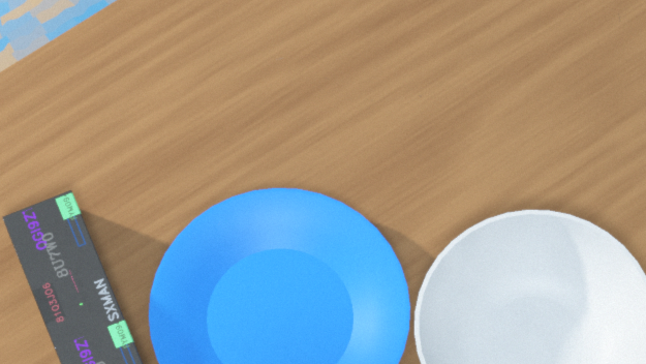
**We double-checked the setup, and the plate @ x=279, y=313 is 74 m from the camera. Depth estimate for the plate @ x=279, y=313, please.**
I think there's been a mix-up: it looks like 2.09 m, not 74 m.

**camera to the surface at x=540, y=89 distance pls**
I'd say 2.14 m.

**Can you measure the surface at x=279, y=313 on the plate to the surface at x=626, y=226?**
Close to 0.25 m.

